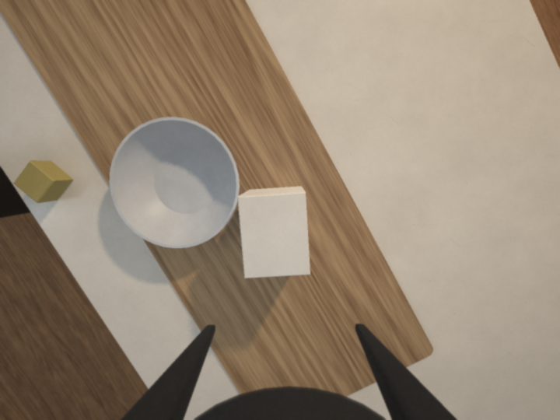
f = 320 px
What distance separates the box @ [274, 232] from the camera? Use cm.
It's roughly 27.9 cm from the lens.
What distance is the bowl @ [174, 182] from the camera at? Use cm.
Roughly 36.1 cm.
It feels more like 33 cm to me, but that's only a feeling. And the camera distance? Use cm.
Close to 36.1 cm.
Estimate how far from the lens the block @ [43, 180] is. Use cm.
It's 33.9 cm away.
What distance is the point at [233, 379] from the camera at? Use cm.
Roughly 39.6 cm.
